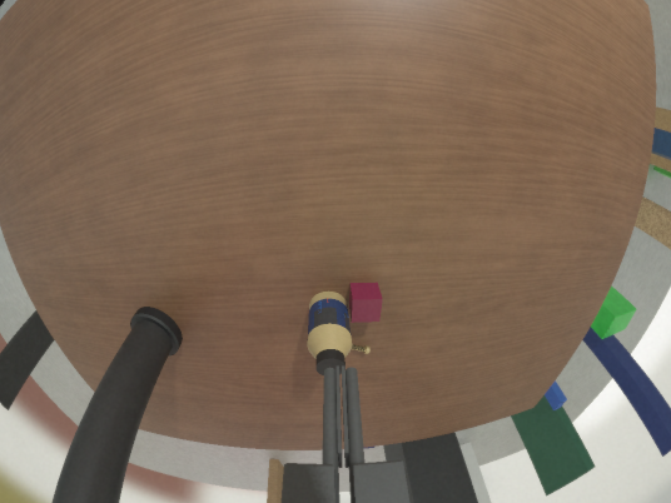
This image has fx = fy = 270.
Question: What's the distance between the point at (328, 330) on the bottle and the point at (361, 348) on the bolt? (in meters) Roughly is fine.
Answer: 0.12 m

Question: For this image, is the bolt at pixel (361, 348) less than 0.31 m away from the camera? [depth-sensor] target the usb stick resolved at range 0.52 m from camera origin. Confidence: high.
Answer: no

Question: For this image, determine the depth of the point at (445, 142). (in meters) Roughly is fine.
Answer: 0.25 m

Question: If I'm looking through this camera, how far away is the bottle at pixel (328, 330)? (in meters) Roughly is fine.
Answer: 0.27 m

